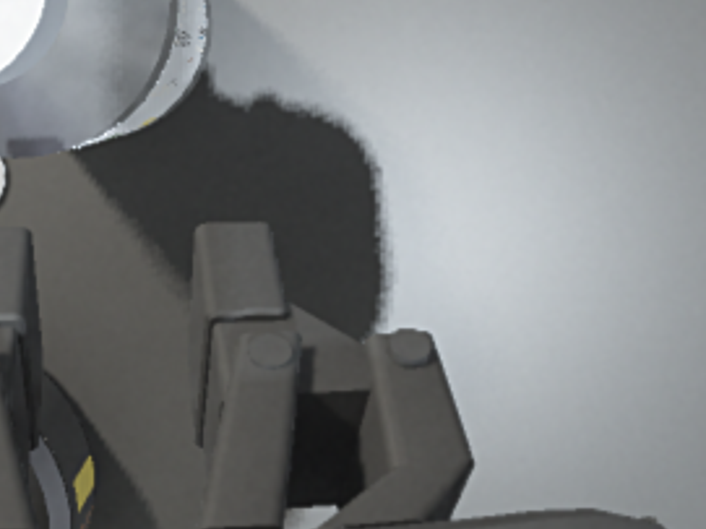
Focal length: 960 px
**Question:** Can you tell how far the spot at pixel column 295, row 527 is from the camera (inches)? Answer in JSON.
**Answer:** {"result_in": 10}

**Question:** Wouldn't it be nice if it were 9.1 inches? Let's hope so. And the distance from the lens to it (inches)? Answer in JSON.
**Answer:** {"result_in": 10}

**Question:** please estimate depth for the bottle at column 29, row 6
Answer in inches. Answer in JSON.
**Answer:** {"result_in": 4.7}

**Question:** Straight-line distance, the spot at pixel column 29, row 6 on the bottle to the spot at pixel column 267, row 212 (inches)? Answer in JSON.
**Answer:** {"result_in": 4.8}

